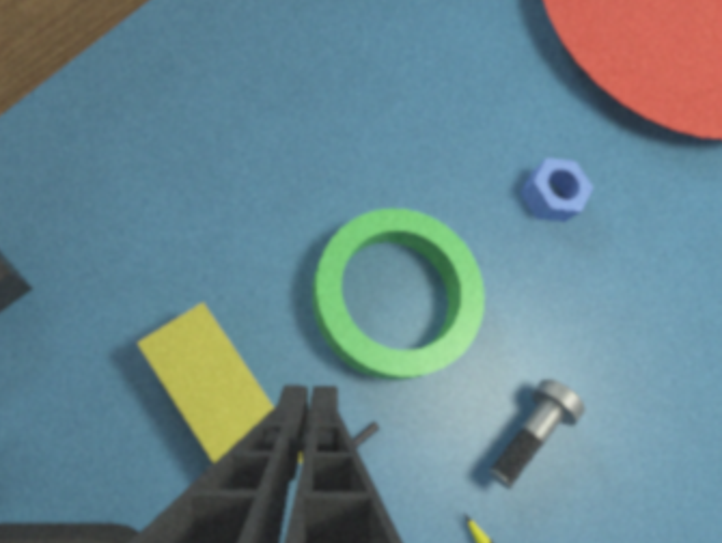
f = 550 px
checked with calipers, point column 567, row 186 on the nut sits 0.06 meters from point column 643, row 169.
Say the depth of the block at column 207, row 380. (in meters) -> 0.23 meters.
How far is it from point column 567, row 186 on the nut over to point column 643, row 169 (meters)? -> 0.06 meters.
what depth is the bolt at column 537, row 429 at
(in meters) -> 0.26 meters.
